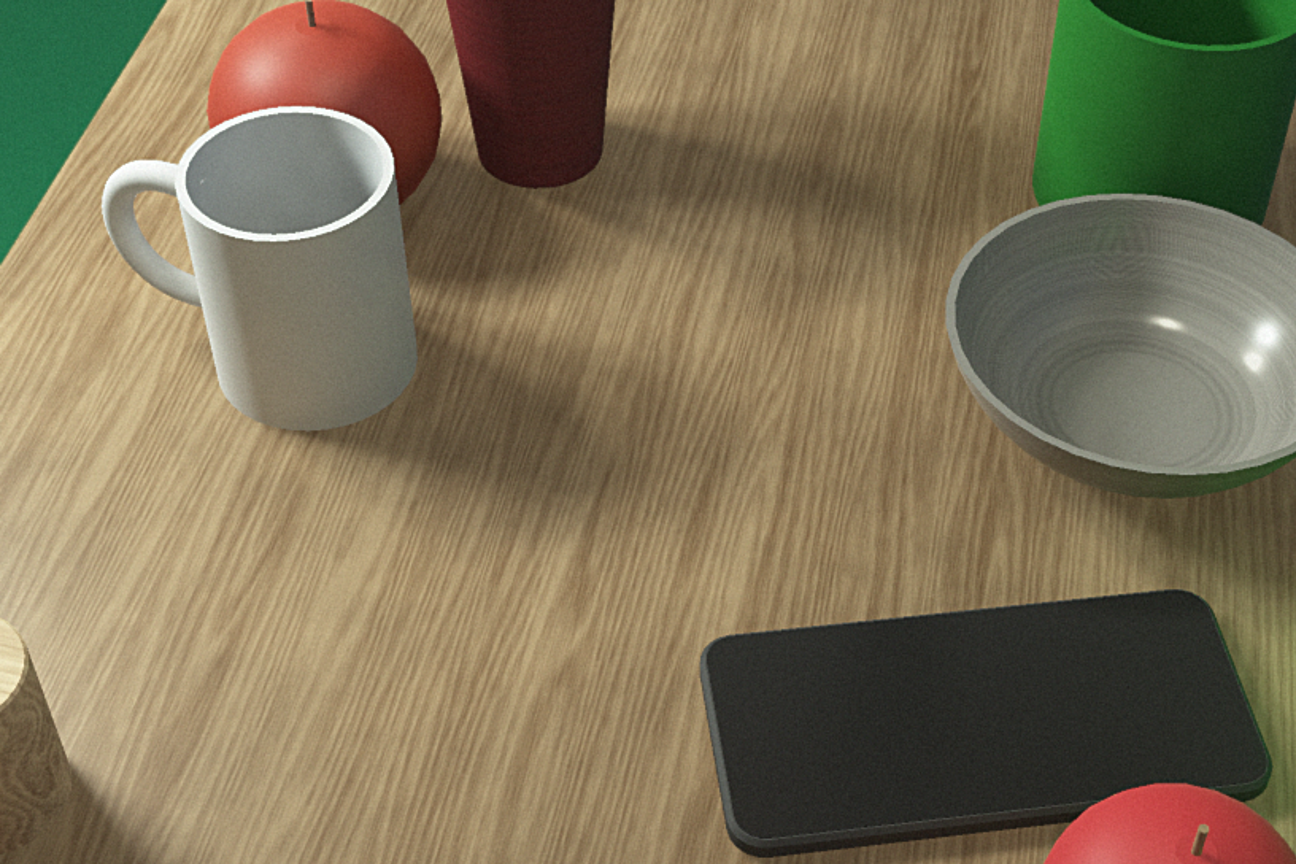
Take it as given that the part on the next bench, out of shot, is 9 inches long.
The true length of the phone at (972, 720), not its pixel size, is 6 inches.
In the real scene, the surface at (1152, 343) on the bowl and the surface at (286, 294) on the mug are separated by 12 inches, point to point.
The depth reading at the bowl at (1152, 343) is 29 inches.
